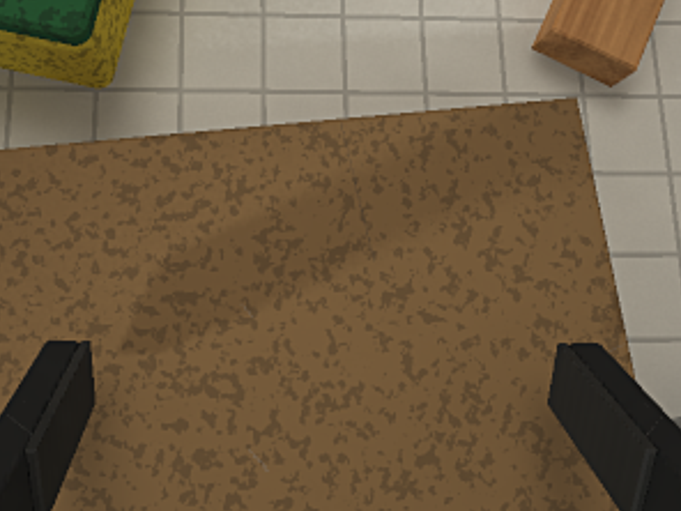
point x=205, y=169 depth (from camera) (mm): 117
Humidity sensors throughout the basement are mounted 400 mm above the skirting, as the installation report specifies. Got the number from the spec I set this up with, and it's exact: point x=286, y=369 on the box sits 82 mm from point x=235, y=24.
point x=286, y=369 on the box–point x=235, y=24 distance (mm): 82
